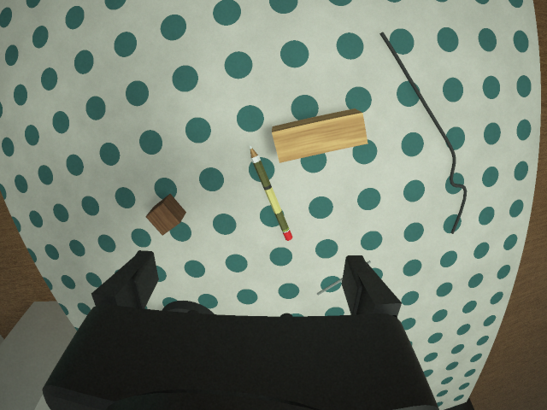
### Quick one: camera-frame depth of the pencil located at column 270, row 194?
0.33 m

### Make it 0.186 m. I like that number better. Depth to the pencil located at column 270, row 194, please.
0.33 m

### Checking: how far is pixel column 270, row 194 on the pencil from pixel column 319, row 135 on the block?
0.085 m

